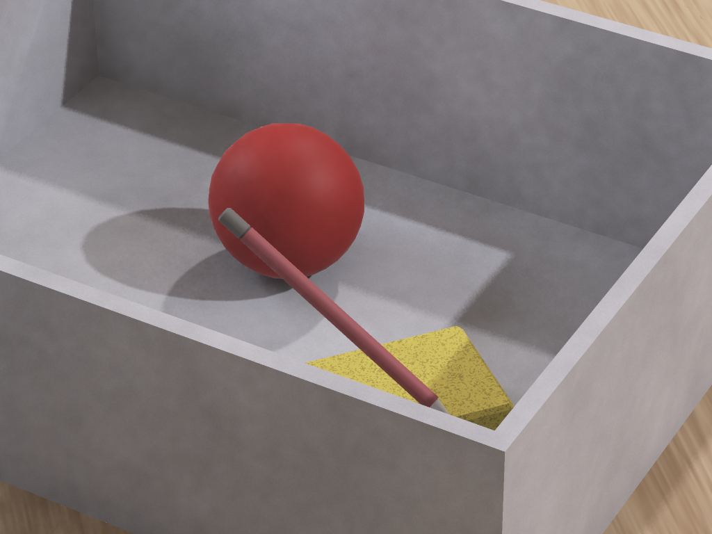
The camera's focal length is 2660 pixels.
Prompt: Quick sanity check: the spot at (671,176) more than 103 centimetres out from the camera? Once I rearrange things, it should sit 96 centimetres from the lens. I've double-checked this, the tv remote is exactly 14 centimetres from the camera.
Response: Yes.

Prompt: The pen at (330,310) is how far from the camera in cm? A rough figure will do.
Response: Approximately 114 centimetres.

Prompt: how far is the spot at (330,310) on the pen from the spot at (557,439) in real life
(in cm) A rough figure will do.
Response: Somewhere around 14 centimetres.

